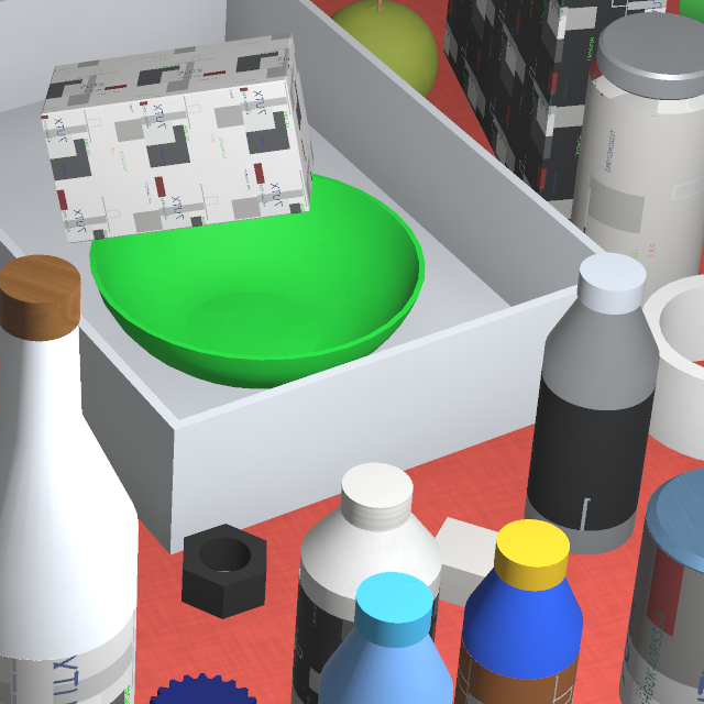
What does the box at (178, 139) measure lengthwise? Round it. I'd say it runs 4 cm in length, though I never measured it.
13 cm.
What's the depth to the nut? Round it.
144 cm.
